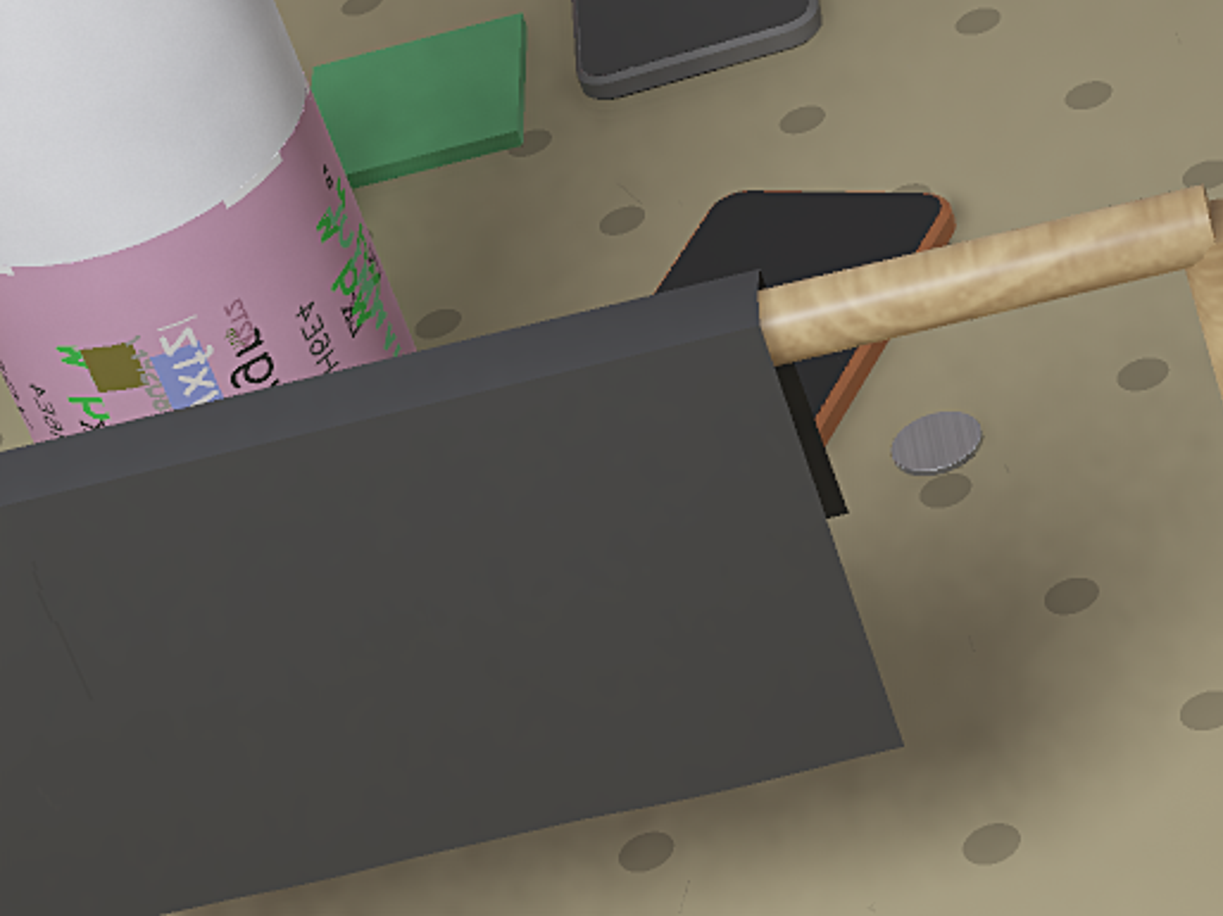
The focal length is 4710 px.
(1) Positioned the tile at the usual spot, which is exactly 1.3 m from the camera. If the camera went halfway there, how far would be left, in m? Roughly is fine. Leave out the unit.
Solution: 0.65
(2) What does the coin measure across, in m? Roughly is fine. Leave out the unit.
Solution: 0.02
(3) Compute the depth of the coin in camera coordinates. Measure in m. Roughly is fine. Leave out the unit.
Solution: 1.11
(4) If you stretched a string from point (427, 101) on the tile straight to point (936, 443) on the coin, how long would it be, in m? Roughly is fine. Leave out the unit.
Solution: 0.25
